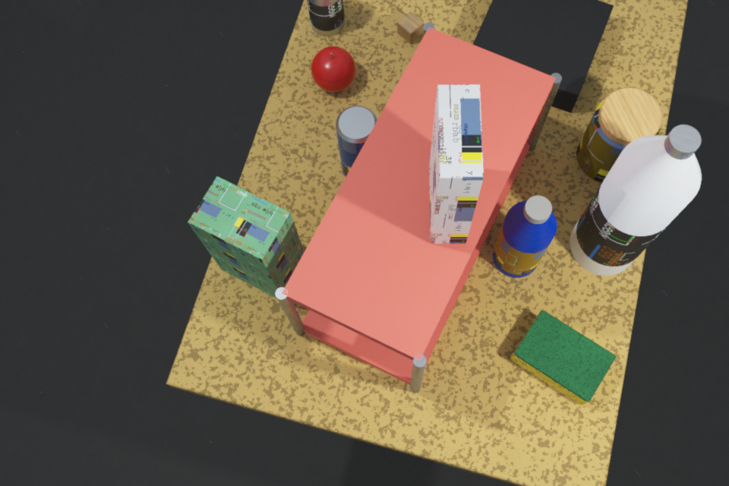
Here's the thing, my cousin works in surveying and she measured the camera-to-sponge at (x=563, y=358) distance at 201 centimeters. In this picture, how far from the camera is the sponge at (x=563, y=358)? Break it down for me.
Depth = 201.0 cm (your figure)
There's nothing to calculate: the depth is 201.0 cm.
